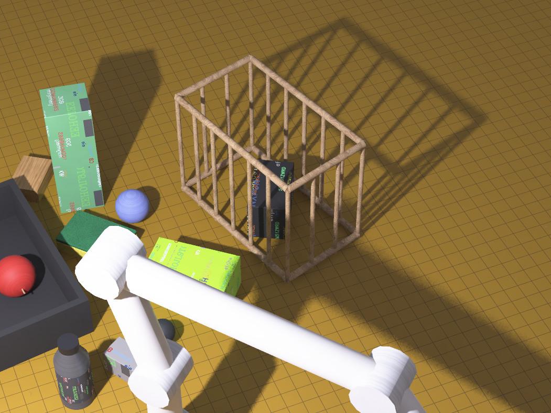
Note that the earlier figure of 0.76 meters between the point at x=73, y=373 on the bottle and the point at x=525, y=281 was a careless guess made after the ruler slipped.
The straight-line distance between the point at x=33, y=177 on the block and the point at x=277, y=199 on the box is 0.42 meters.
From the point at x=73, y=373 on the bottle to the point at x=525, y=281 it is 0.73 meters.
